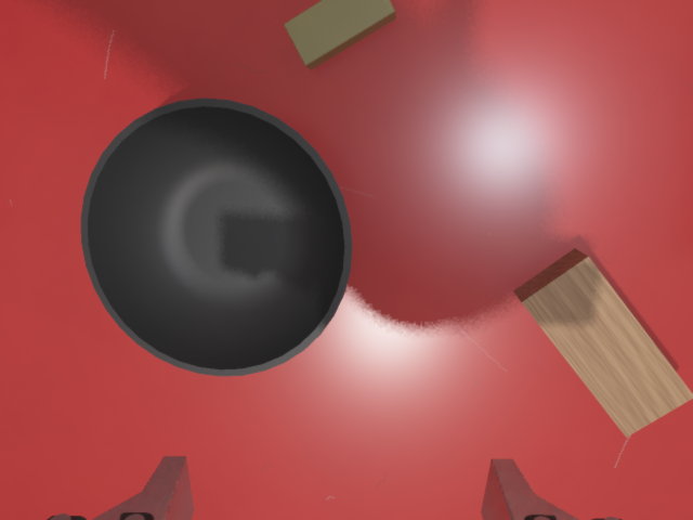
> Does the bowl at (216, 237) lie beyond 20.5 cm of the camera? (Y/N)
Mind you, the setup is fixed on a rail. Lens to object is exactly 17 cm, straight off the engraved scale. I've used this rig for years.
N
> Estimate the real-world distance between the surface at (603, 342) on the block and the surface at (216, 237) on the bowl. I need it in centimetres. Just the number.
12.1
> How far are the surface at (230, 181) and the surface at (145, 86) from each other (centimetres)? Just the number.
4
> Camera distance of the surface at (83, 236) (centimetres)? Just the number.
15.4
